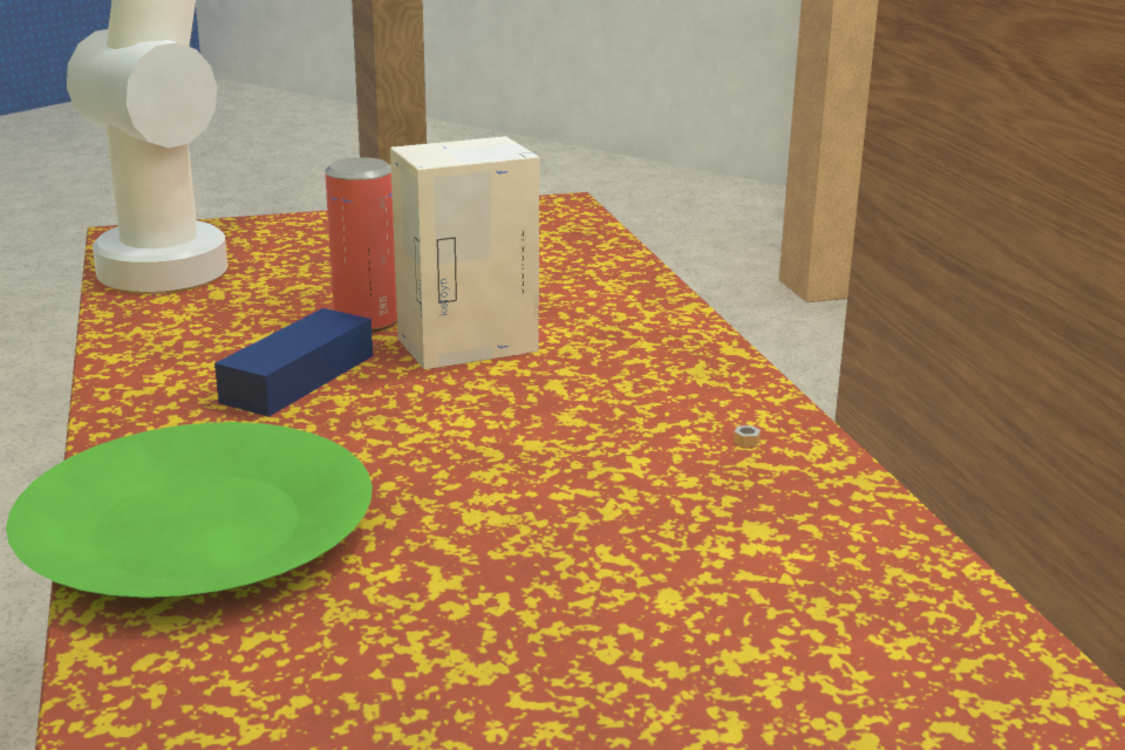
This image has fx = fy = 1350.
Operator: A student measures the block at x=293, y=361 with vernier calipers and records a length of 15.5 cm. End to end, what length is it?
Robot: 15.5 cm
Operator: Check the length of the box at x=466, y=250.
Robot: 19.5 cm
